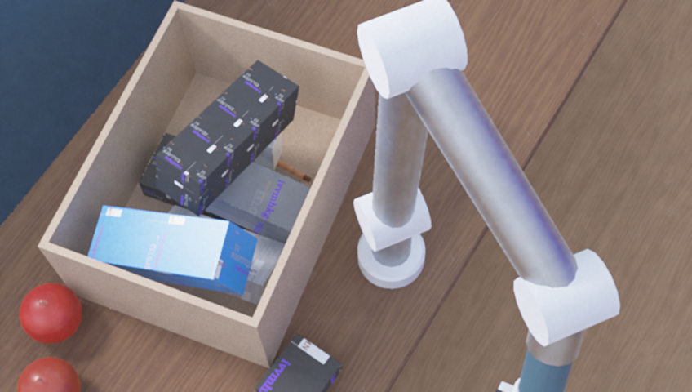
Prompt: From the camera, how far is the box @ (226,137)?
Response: 52.9 inches.

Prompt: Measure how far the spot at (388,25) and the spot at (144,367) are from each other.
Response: 27.6 inches.

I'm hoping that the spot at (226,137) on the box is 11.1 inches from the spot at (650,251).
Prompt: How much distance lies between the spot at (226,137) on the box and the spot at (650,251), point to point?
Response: 44.3 inches.

